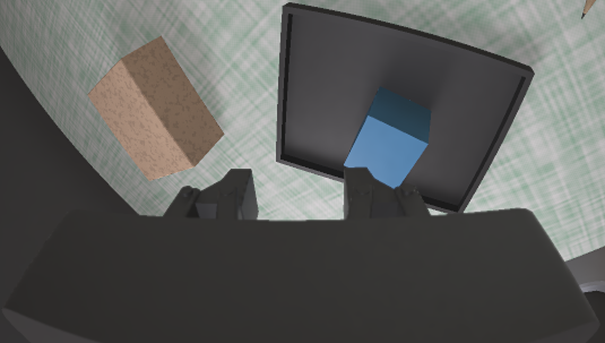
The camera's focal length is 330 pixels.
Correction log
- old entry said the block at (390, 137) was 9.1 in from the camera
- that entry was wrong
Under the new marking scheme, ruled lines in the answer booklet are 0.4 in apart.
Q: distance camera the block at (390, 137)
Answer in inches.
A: 7.4
